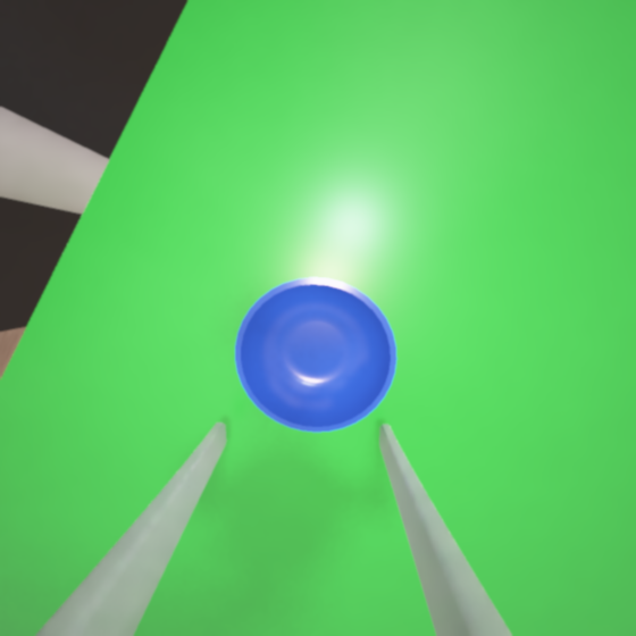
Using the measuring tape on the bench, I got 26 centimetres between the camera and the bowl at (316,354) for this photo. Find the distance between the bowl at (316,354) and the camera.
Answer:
26 centimetres.
